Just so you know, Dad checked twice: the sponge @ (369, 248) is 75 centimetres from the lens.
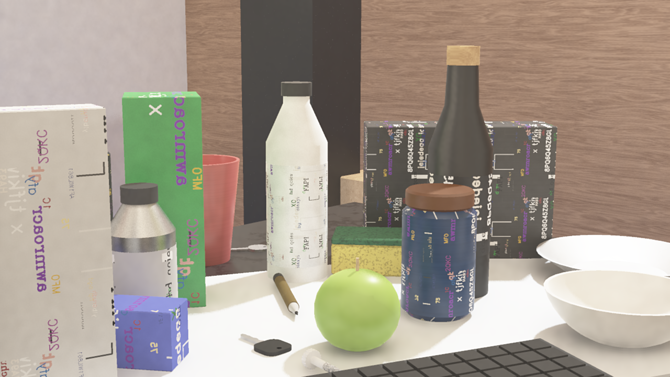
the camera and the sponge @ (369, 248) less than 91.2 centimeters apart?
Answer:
yep
